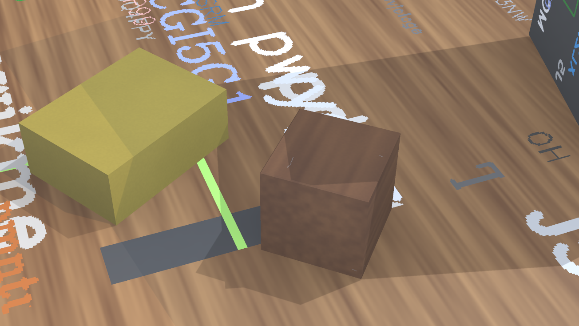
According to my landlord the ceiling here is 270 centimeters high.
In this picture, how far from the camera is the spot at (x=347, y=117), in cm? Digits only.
30.8
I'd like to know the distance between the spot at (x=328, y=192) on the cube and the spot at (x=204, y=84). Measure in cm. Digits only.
7.2
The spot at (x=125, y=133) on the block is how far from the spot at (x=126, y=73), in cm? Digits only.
3.1
